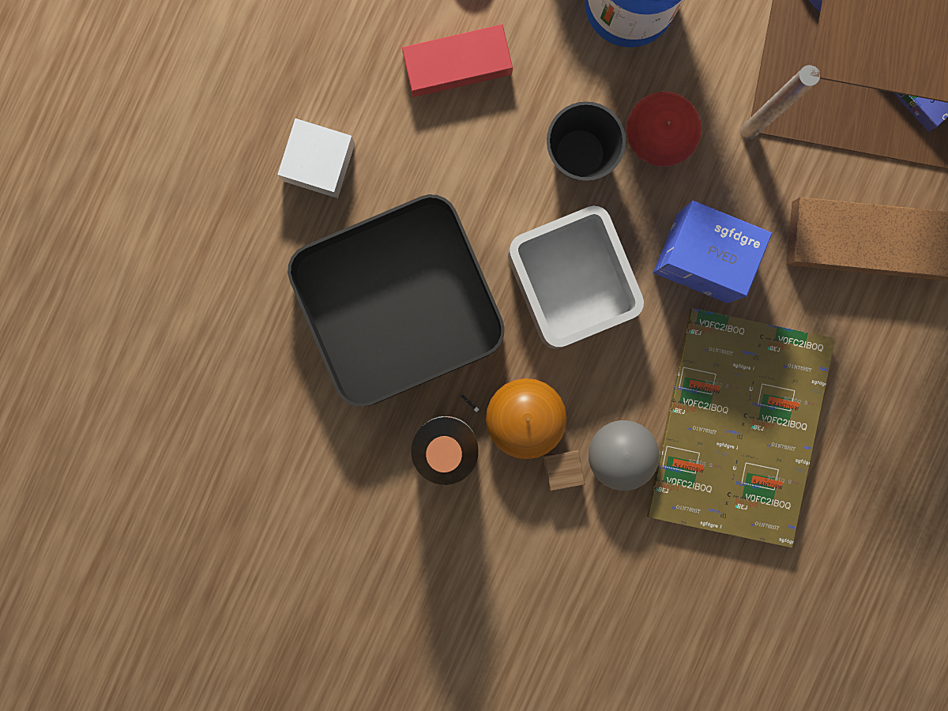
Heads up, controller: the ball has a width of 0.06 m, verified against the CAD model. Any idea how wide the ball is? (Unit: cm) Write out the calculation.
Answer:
Real size ≈ 6.0 cm (from the question)
No estimate is needed, so the answer is 6.0 cm.
